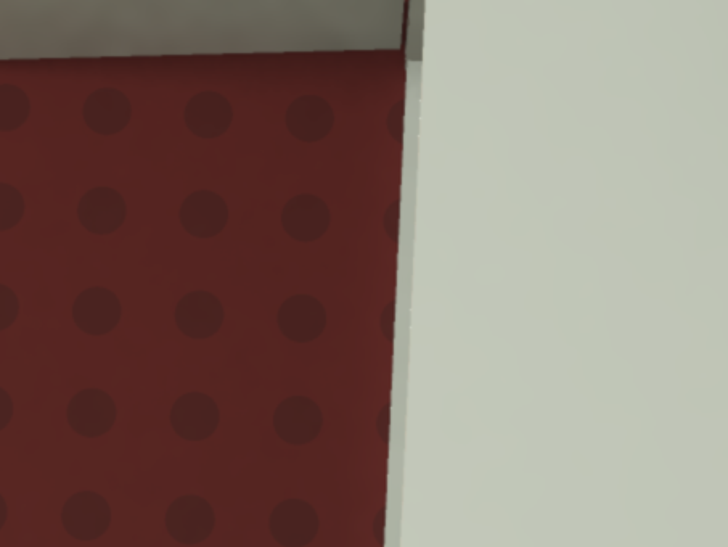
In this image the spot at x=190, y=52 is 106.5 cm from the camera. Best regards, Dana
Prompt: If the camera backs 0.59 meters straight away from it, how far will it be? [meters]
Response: Going by the figure you gave, it's 1.655 meters.

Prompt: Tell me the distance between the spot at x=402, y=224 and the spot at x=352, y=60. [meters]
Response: I get 0.066 meters.

